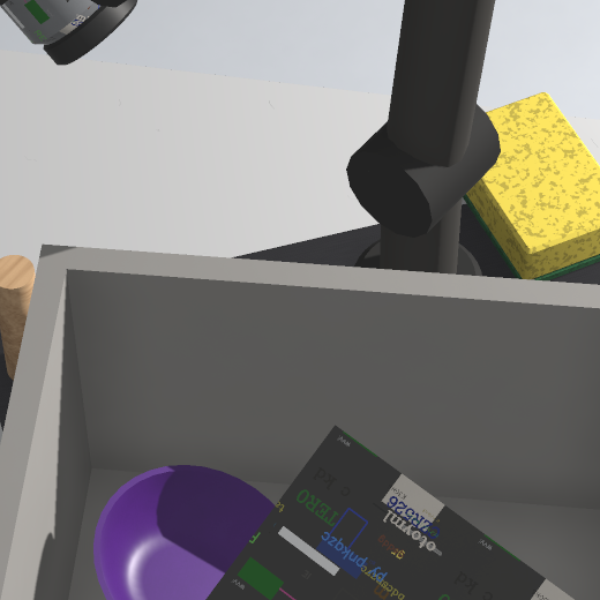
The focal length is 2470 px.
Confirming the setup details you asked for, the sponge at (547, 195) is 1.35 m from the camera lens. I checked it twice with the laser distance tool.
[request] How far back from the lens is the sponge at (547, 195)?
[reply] 1.35 m.
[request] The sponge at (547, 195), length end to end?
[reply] 0.11 m.
